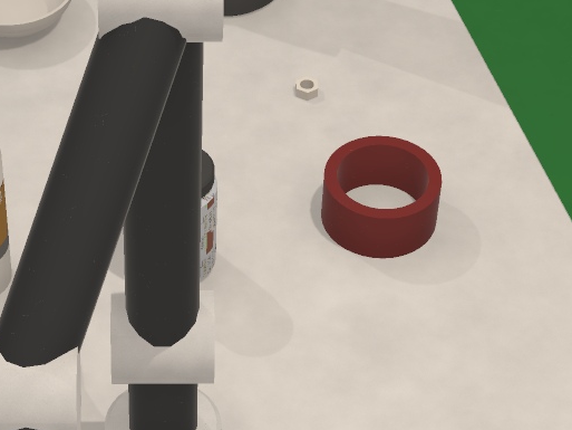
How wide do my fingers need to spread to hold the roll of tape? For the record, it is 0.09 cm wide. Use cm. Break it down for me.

0.09 cm can't be right, so I'll go by the picture.
Distance from the camera: about 166.3 cm
Opposite edges: (322, 192), (438, 201)
Apparent size = sqrt((438 - 322)^2 + (201 - 192)^2) = 116 px
Focal length: about 2010 px
Physical size = distance from the camera * apparent size / focal length = 166.3 * 116 / 2010 = 9.6 cm
